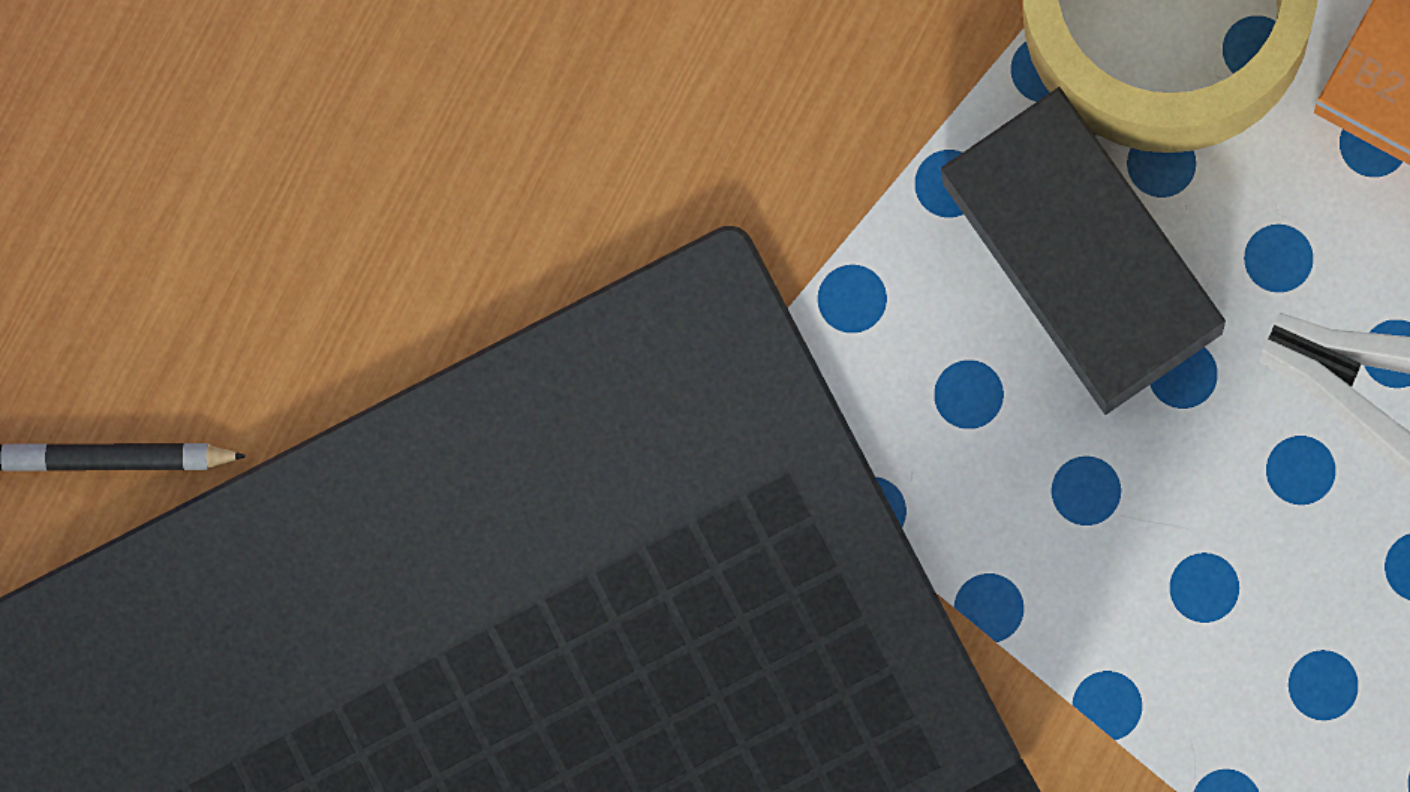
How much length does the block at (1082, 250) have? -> 0.1 meters
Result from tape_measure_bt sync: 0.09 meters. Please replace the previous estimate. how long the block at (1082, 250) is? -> 0.09 meters
